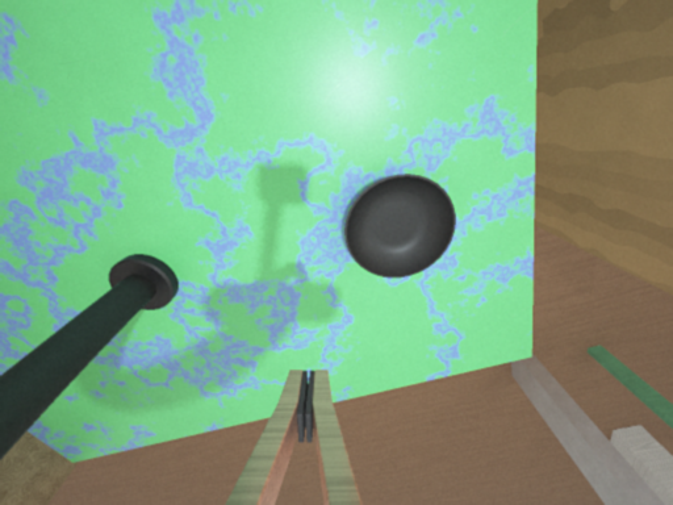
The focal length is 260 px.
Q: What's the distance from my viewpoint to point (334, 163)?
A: 337mm
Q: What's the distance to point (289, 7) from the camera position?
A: 269mm
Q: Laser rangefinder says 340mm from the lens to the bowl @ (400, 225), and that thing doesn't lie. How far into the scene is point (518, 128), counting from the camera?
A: 296mm
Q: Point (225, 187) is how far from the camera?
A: 317mm
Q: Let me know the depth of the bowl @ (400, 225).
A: 340mm
